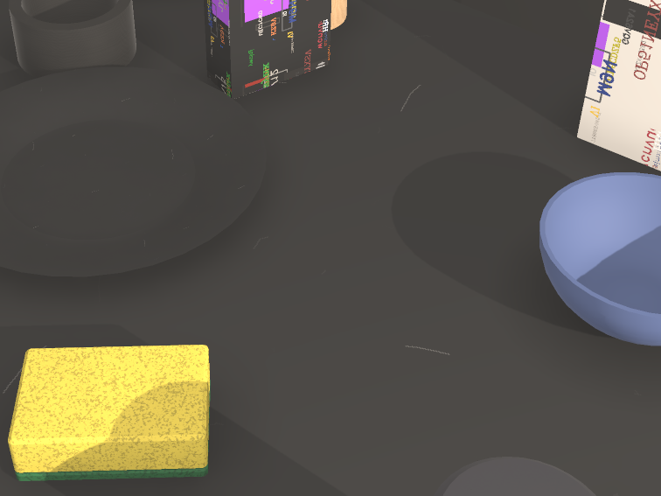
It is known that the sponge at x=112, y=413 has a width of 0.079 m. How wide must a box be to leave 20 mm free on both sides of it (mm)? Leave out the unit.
119
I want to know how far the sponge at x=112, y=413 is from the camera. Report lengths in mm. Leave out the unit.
646
